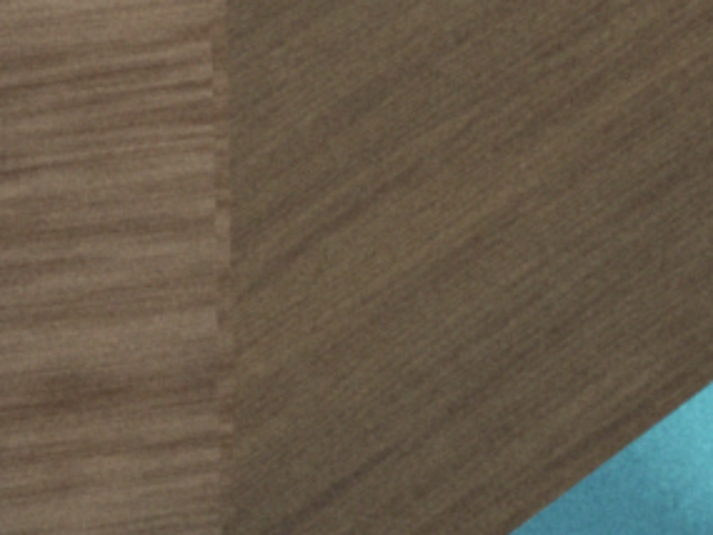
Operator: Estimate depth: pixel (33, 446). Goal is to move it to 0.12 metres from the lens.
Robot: 2.04 metres.
